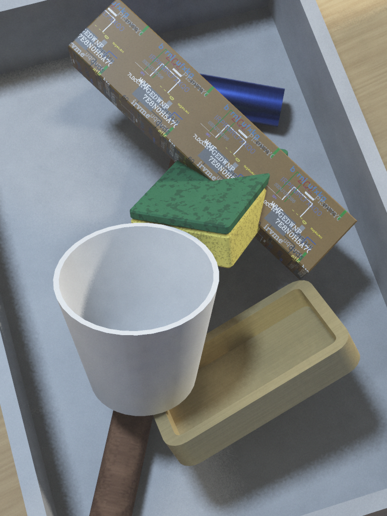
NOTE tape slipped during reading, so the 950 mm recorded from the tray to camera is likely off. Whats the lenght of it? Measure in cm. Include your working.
Distance ~ 58.1 cm
Edge pixels: (157, 425), (337, 317)
Apparent span = sqrt((337 - 157)**2 + (425 - 317)**2) = 210 px
Focal length ~ 1020 px
True span = distance * apparent span / focal length = 58.1 * 210 / 1020 = 12.0 cm
